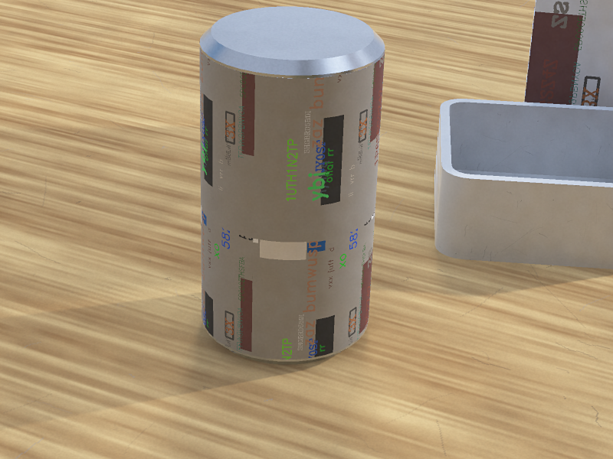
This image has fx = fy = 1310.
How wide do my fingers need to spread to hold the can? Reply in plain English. Approximately 6.4 cm.
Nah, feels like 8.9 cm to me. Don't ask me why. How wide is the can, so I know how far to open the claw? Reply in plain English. Around 6.4 cm across.
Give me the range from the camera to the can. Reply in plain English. That's 45.6 cm.
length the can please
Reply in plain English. It's 13.3 cm long.
